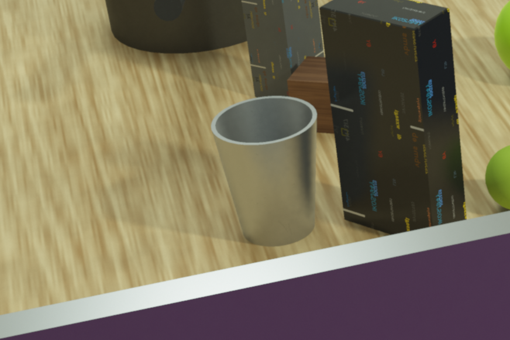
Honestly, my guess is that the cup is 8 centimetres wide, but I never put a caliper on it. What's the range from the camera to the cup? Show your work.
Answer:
True size ≈ 6.4 cm
Opposite edges: (224, 171), (315, 171)
Apparent size = 315 - 224 = 91 px
Focal length ≈ 1780 px
Distance = focal length * true size / apparent size = 1780 * 6.4 / 91 = 125.2 cm
